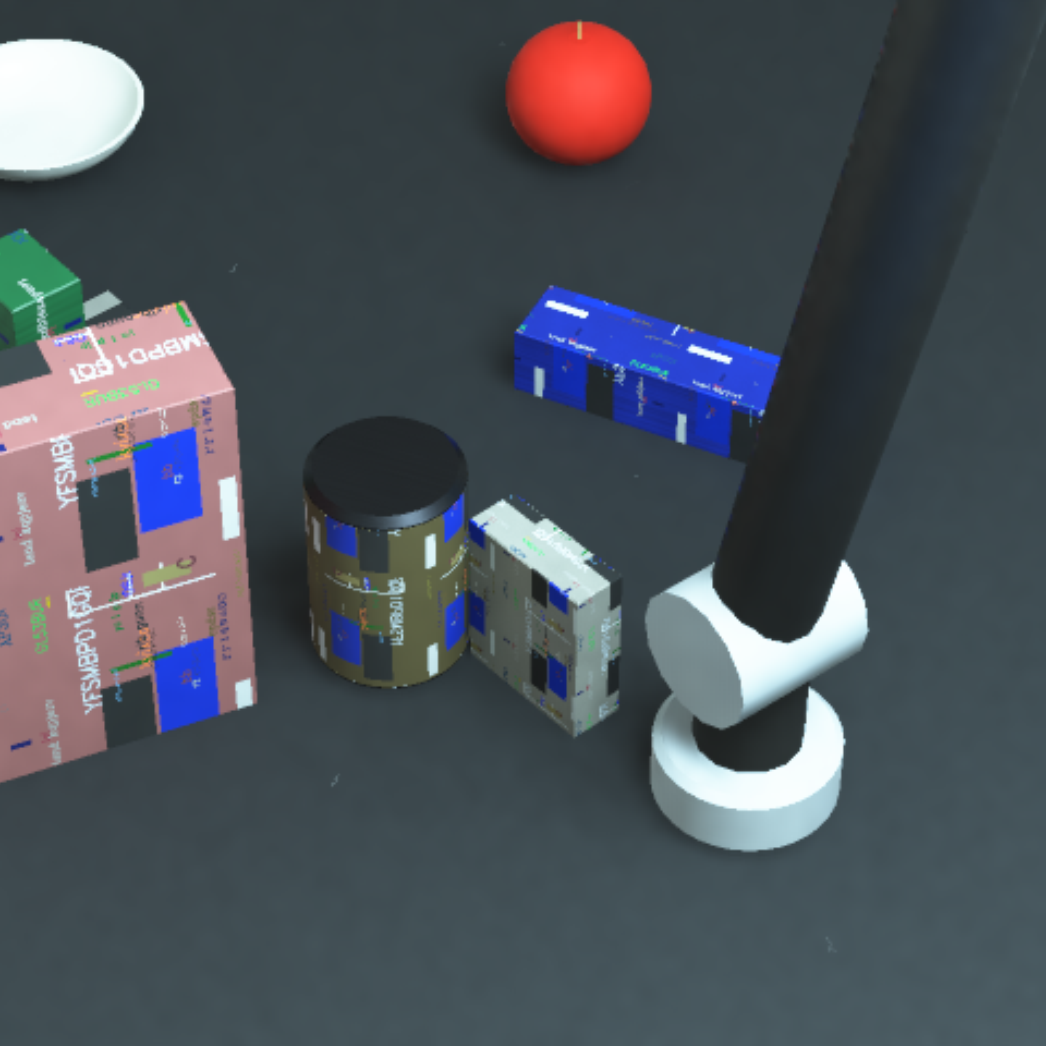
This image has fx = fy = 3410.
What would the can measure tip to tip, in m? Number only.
0.13

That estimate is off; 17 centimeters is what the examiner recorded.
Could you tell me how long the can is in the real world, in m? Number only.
0.17

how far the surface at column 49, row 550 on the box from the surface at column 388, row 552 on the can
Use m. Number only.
0.21

